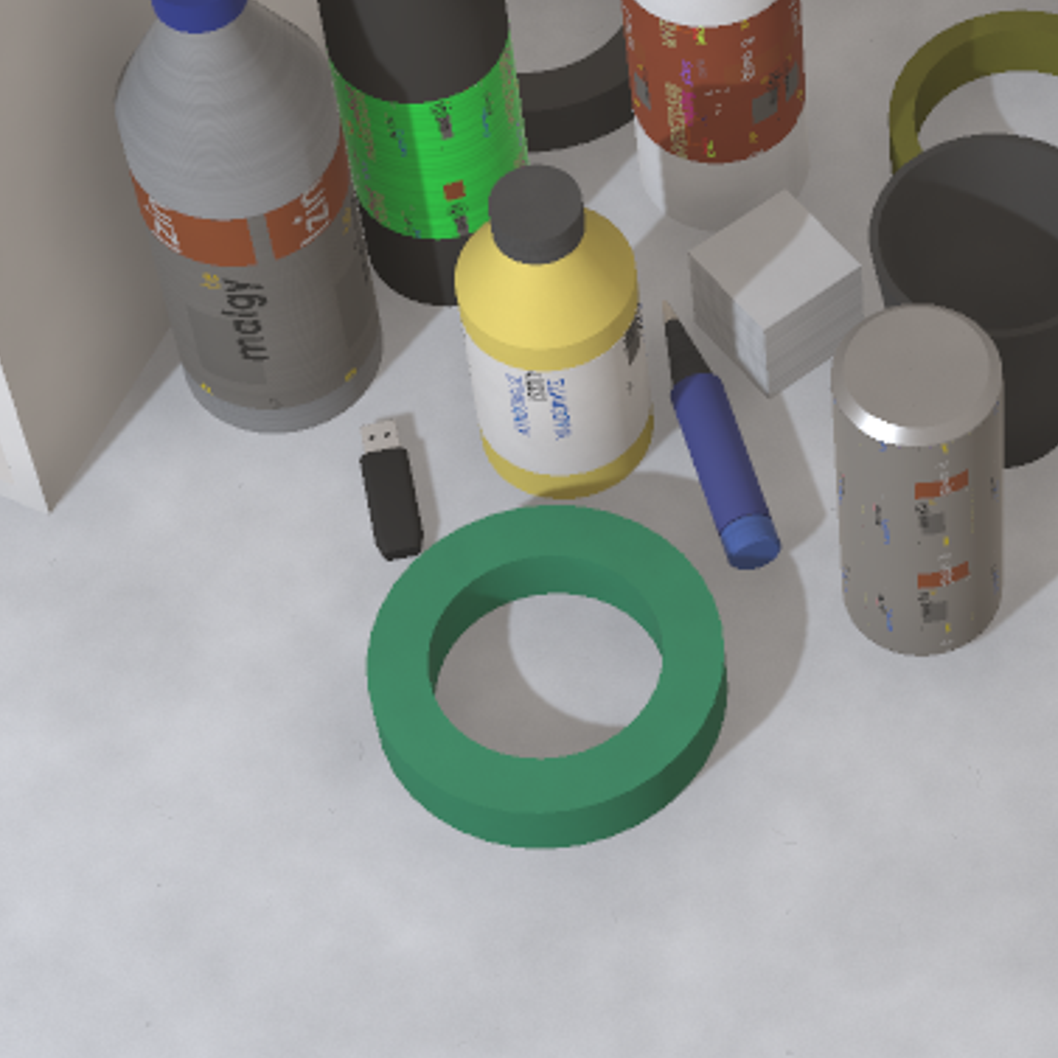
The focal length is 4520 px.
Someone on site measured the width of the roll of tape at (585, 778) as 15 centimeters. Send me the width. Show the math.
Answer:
Real span = 15.0 cm (from the question)
No estimate is needed, so the answer is 15.0 cm.
